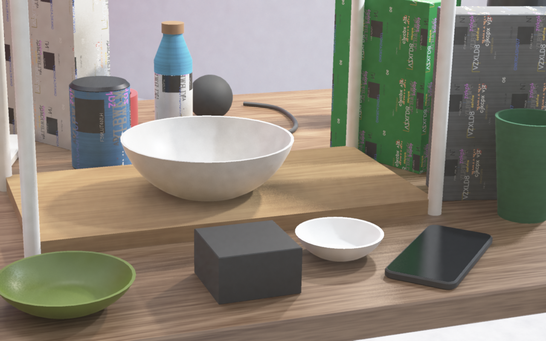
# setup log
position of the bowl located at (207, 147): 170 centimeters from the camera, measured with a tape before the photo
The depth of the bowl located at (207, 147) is 170 centimeters.
